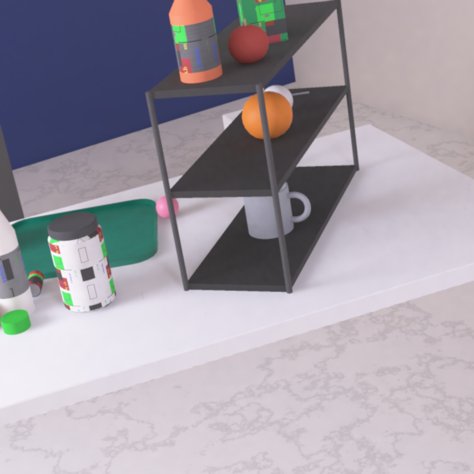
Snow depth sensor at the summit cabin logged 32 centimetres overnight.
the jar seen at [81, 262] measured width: 8 centimetres.
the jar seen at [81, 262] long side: 16 centimetres.
